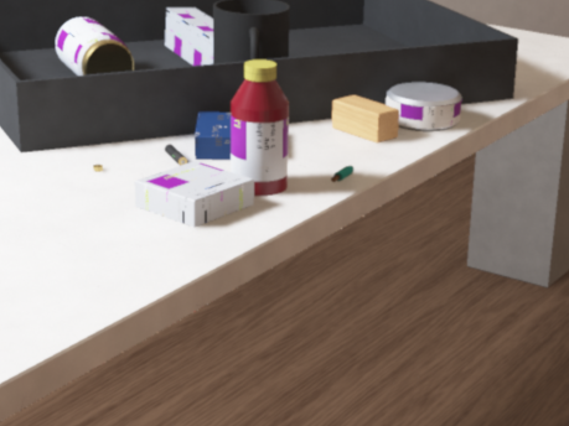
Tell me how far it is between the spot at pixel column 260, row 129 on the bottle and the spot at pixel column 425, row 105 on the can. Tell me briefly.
Around 0.28 meters, point to point.
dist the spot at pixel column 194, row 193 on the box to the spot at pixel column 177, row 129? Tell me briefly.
About 0.25 meters apart.
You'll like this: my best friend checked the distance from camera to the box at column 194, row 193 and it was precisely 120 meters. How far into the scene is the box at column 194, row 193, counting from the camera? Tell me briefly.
120 meters can't be right. It looks like about 1.22 meters.
